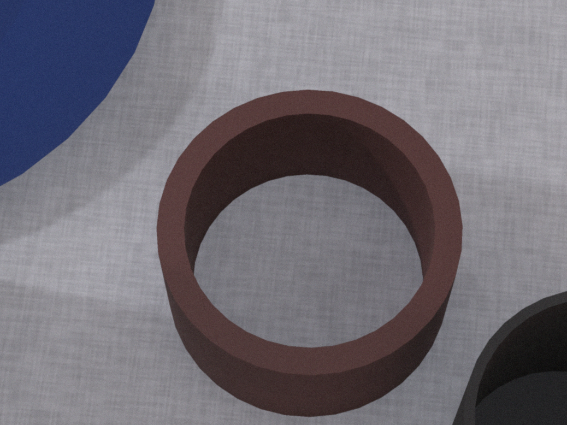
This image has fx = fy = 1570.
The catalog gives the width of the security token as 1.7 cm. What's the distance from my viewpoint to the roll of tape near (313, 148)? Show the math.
Actual size ≈ 9.1 cm
Edge pixels: (158, 215), (451, 288)
Size in pixels = √((451 - 158)² + (288 - 215)²) = 302 px
Depth = focal length × actual size / size in pixels = 1570 × 9.1 / 302 = 47.3 cm
